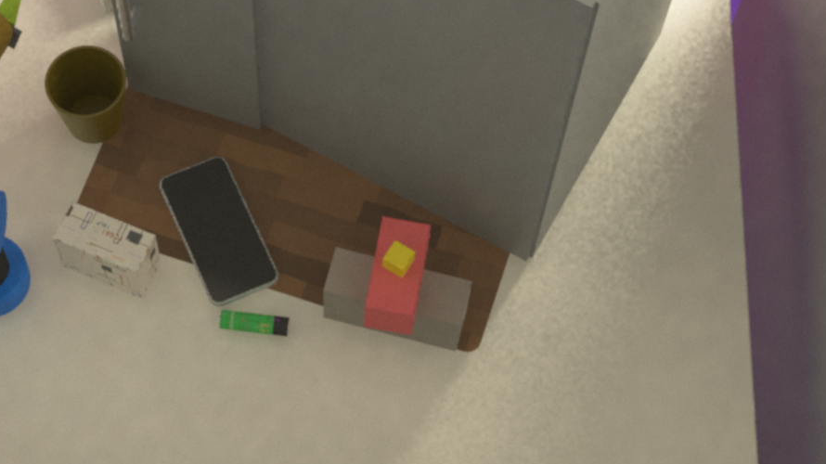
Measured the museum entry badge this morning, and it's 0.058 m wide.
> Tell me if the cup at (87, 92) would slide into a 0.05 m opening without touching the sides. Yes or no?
no
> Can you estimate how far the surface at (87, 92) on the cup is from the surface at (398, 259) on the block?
0.41 m
